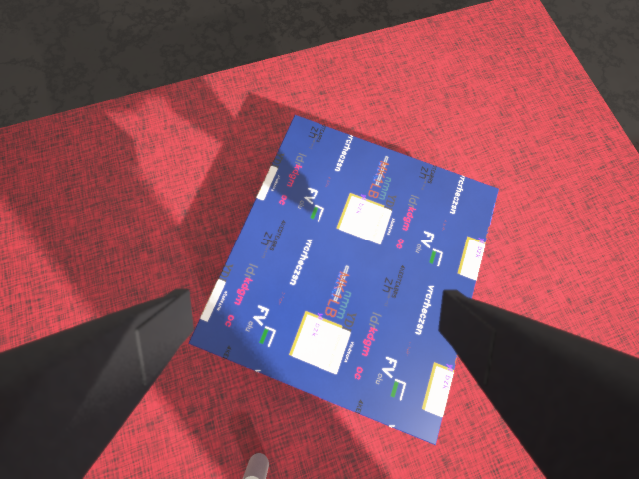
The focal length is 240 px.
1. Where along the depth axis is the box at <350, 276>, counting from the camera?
6.5 in
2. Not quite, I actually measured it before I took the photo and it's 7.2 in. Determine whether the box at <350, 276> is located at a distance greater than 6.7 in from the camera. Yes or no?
yes
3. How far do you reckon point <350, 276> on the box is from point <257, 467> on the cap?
6.8 in
